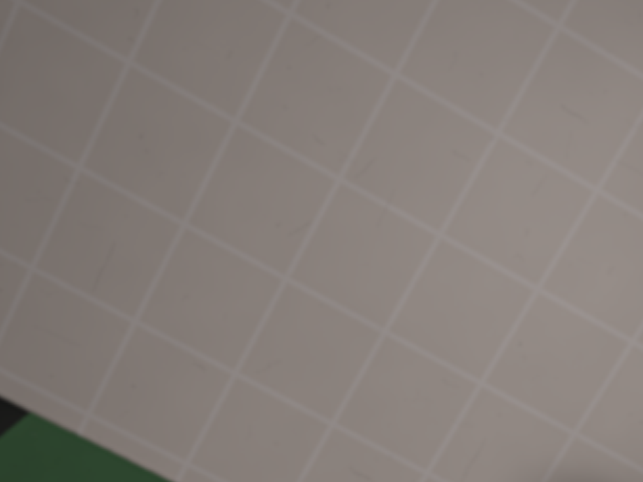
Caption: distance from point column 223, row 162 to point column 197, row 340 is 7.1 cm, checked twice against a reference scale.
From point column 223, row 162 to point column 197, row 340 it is 7.1 cm.
